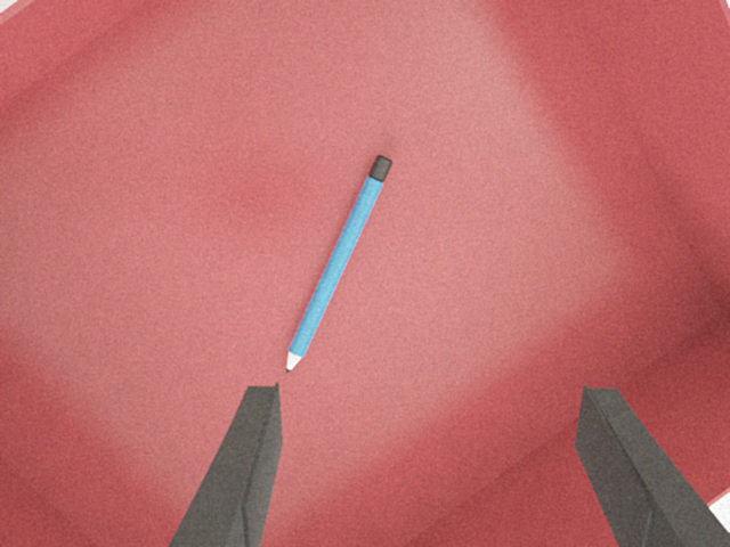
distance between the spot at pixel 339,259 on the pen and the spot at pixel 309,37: 0.092 m.
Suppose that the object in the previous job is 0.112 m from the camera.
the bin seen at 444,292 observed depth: 0.297 m.
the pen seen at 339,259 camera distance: 0.275 m.
